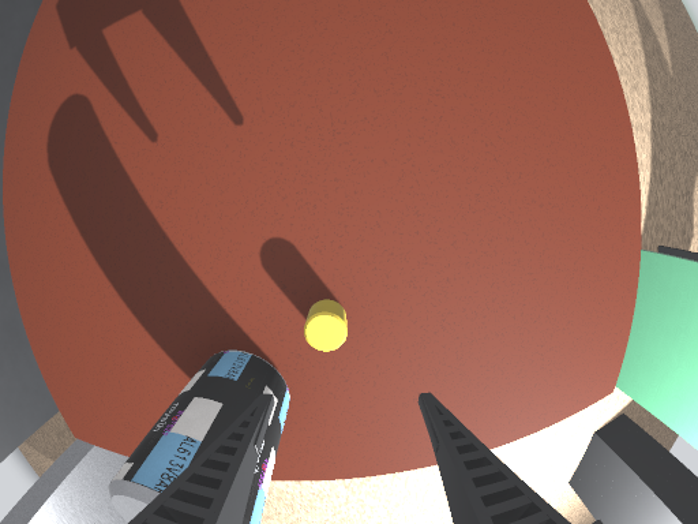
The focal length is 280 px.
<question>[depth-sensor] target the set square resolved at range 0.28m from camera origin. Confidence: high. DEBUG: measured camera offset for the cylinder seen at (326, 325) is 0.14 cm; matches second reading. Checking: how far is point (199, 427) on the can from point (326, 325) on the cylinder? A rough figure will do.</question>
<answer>That's roughly 0.08m.</answer>
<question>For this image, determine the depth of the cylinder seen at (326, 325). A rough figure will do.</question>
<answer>0.14 cm can't be right. It looks like about 0.14m.</answer>
